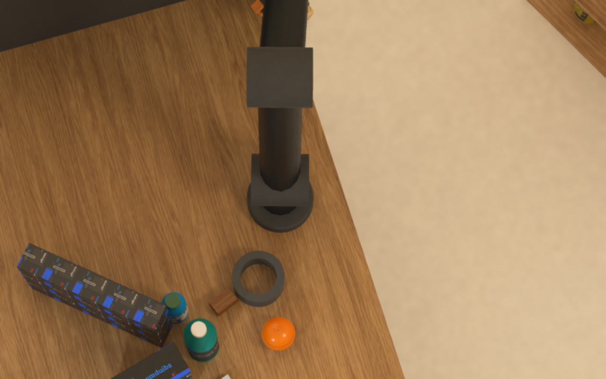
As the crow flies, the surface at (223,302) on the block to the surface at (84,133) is 0.48 meters.
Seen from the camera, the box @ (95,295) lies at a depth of 3.04 meters.
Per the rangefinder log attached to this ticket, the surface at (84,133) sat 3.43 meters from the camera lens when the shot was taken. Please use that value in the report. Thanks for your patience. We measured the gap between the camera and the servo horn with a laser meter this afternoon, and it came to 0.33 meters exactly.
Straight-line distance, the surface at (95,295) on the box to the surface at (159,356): 0.18 meters.
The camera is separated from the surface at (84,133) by 3.43 meters.
